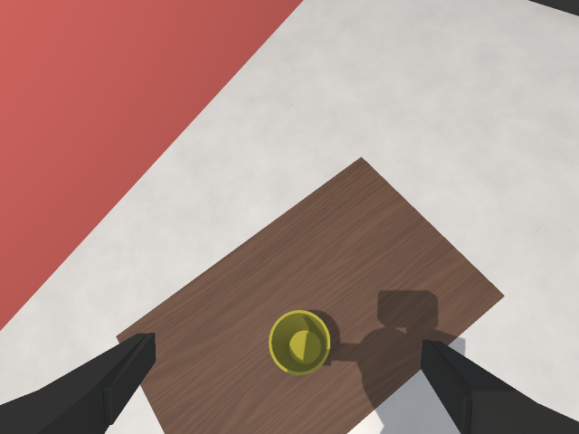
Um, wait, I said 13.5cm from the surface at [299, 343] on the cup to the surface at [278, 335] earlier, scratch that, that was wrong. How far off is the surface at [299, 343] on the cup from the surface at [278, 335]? approx. 6.1cm
